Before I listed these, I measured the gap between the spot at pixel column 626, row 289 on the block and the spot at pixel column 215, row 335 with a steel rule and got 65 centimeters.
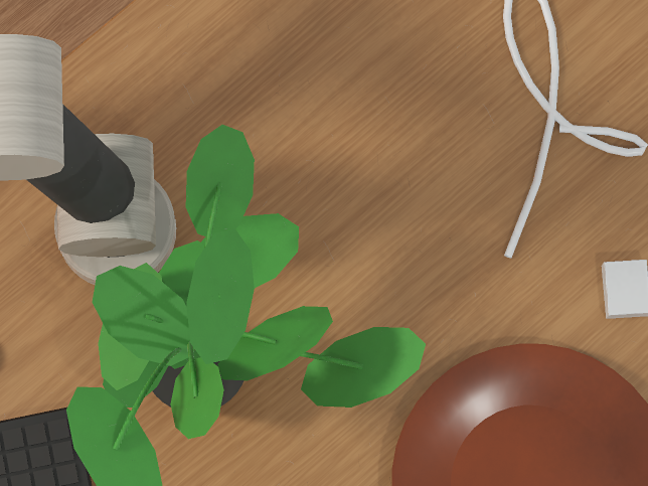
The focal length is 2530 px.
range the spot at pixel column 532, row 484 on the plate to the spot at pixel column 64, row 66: 71 centimeters
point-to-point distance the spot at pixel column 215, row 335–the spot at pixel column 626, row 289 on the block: 65 centimeters
